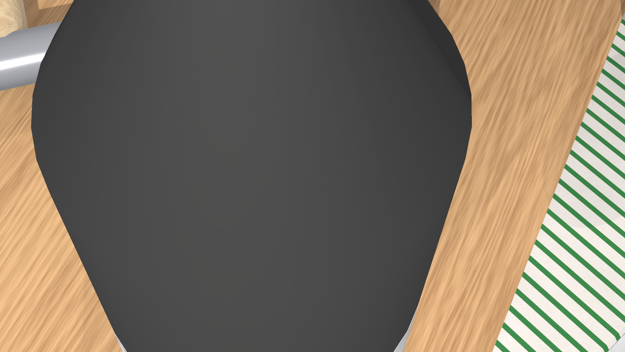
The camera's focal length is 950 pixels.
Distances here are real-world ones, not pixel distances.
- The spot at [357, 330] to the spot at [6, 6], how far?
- around 0.329 m
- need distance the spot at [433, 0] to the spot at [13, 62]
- around 0.216 m
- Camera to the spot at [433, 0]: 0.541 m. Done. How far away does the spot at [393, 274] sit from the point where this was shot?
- around 0.199 m
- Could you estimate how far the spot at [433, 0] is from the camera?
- 0.541 m
